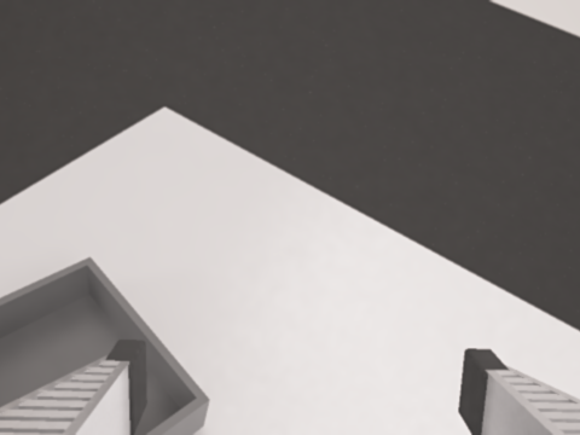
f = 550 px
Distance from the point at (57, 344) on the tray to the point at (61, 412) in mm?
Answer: 377 millimetres
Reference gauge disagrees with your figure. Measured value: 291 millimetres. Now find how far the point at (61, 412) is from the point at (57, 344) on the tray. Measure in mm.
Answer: 291 millimetres
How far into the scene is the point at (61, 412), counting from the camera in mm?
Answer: 82 millimetres
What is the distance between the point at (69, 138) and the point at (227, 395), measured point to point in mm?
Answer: 1374 millimetres
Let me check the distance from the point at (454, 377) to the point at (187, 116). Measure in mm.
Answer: 1480 millimetres
